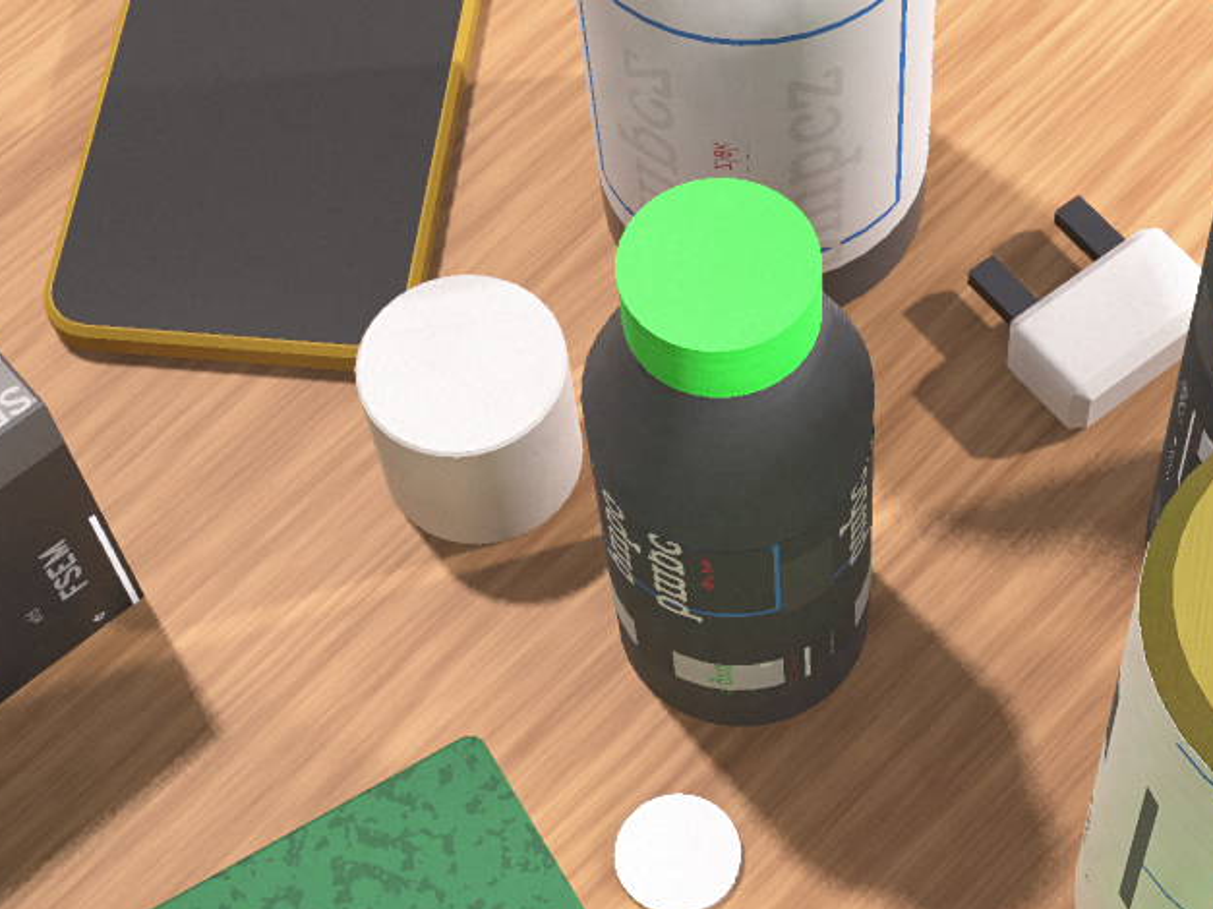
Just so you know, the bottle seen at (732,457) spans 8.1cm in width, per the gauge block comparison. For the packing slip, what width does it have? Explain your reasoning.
Physical size ~ 8.1 cm (your figure)
So the width is 8.1 cm.
